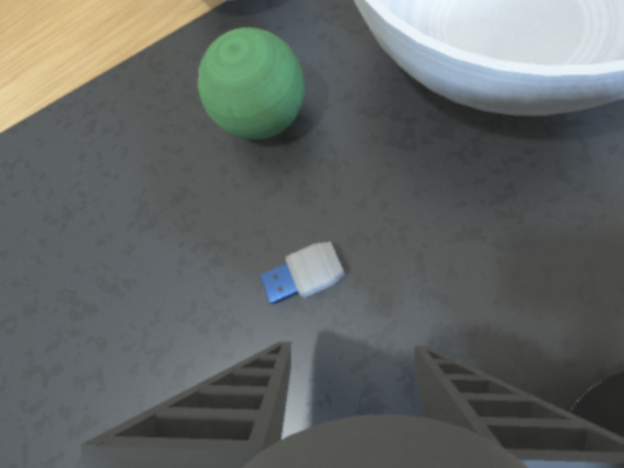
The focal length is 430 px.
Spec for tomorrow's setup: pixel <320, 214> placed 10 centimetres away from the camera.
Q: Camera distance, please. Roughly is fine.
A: 18 centimetres.
